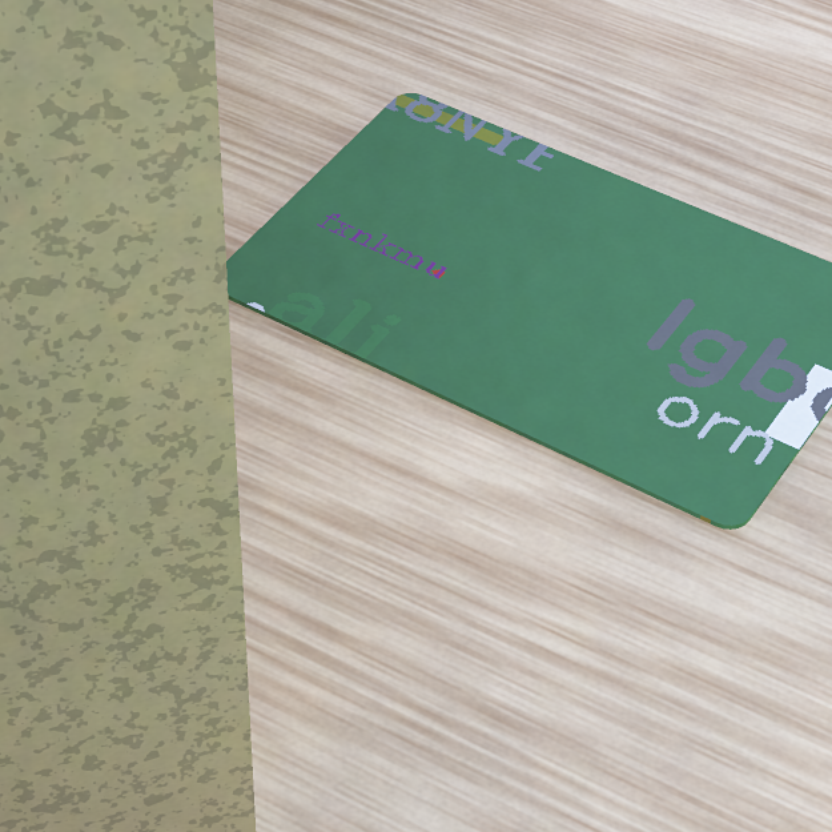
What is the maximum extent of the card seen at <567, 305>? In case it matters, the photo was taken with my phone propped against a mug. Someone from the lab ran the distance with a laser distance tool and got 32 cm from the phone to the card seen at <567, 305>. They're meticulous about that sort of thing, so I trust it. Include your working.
Distance = 32.0 cm (your figure)
Edges: (312, 178), (824, 416)
Size in the image = sqrt((824 - 312)^2 + (416 - 178)^2) = 565 px
Focal length ≈ 2390 px
Actual size = distance * size in the image / focal length = 32.0 * 565 / 2390 = 7.6 cm
